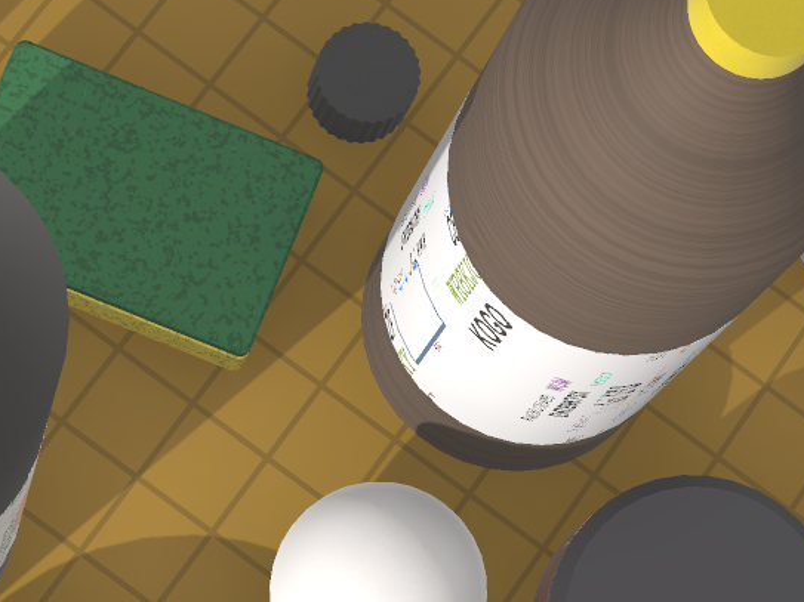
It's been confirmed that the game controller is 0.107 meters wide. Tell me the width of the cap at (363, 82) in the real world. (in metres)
0.029 meters

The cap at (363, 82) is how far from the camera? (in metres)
1.02 meters

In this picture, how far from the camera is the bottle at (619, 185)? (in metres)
0.784 meters

